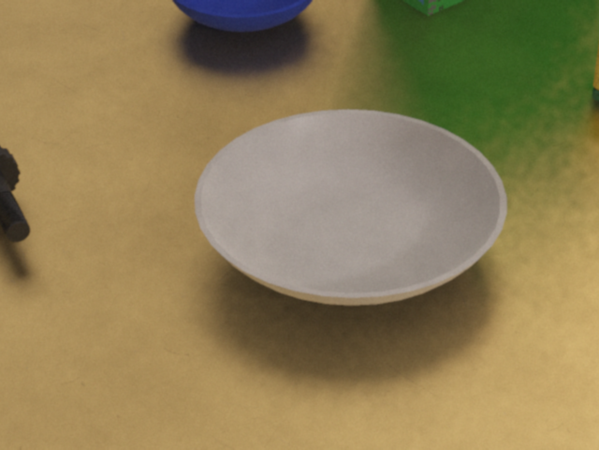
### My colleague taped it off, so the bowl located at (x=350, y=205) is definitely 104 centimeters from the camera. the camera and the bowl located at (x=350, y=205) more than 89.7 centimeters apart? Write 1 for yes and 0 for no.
1

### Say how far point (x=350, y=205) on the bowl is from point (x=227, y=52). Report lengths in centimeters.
Going straight from point (x=350, y=205) on the bowl to point (x=227, y=52) covers 22.2 centimeters.

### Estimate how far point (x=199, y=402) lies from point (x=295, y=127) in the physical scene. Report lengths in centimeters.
The 3D distance between point (x=295, y=127) and point (x=199, y=402) comes to 23.8 centimeters.

